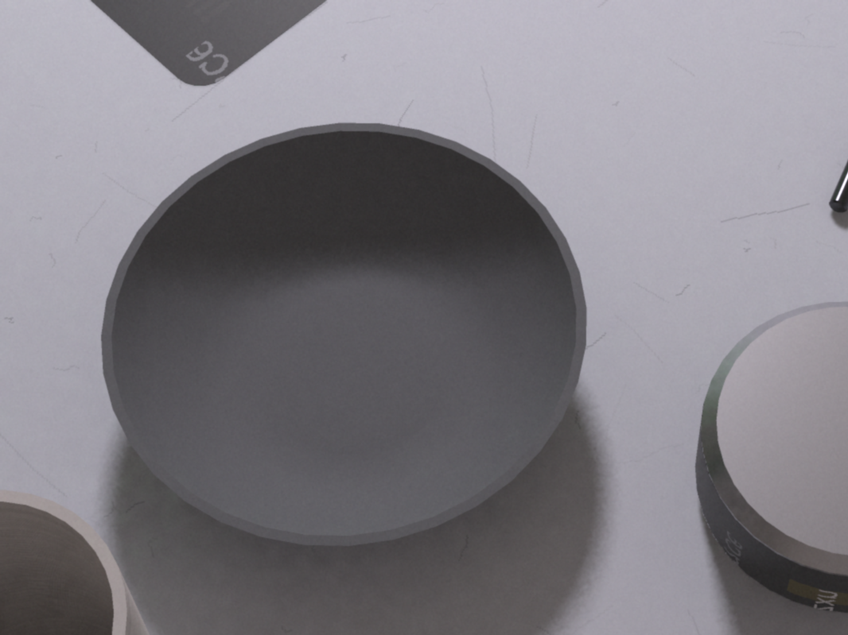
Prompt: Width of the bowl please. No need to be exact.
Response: Roughly 0.14 meters.

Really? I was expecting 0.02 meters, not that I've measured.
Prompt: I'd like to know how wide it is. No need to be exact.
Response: Roughly 0.14 meters.

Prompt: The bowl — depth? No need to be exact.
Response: Roughly 0.63 meters.

